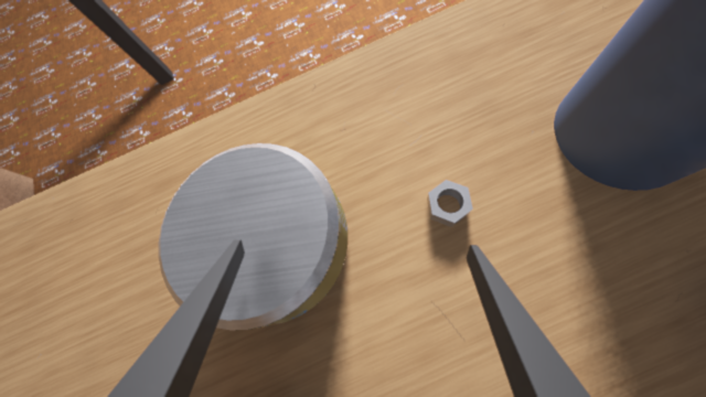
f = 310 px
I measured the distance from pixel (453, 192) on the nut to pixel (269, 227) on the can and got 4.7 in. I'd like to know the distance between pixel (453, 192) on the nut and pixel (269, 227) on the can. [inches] Straight line: 4.7 in.
